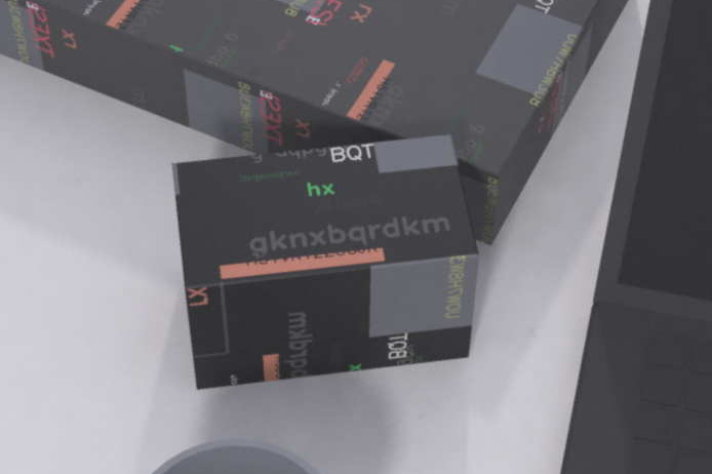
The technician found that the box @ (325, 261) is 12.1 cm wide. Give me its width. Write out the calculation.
Physical size ≈ 12.1 cm, as given
So the width is 12.1 cm.
